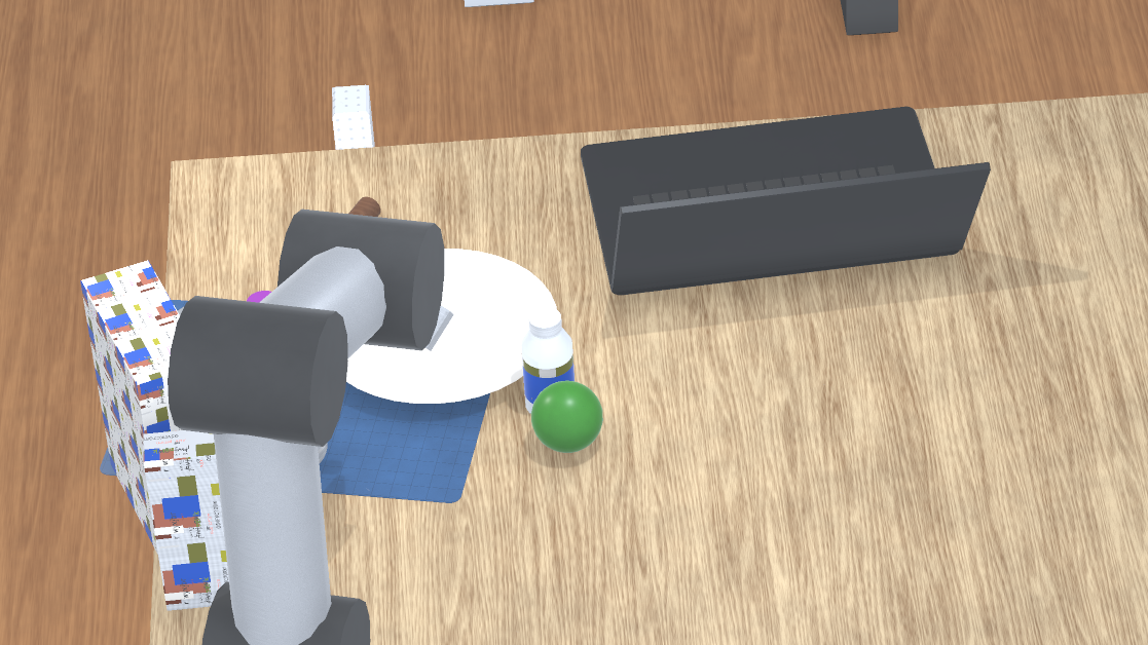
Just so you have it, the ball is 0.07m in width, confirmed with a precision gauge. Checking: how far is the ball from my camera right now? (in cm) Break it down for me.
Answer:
Physical size ≈ 7.0 cm (given)
Edge pixels: (531, 416), (602, 416)
Size in pixels = 602 - 531 = 71 px
Focal length ≈ 3860 px
Depth = focal length * physical size / size in pixels = 3860 * 7.0 / 71 = 380.6 cm
